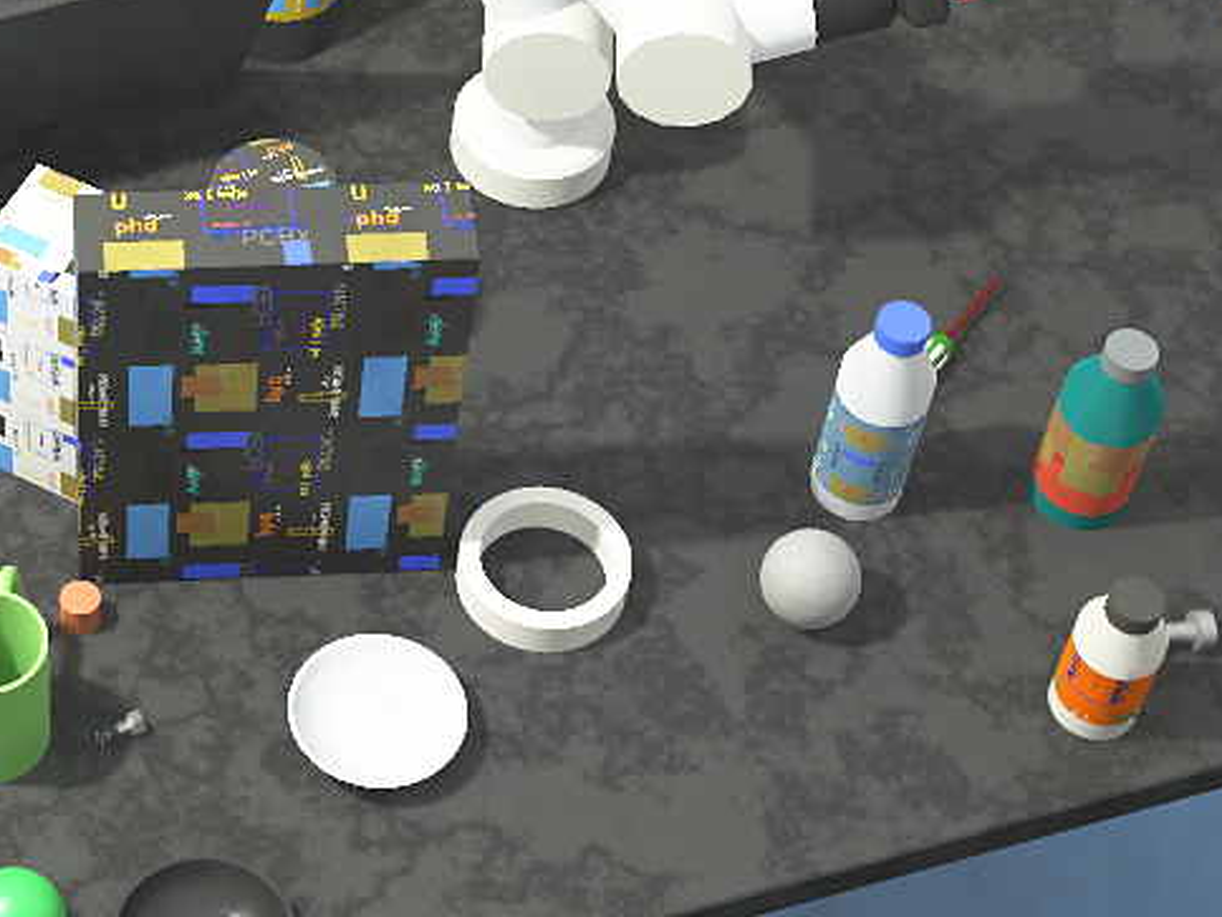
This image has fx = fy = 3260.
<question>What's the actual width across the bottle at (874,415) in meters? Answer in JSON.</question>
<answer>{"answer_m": 0.05}</answer>
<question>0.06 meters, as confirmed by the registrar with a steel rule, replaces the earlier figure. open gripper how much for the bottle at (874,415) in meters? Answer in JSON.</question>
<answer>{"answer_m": 0.06}</answer>
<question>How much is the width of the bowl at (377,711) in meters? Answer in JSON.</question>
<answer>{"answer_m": 0.11}</answer>
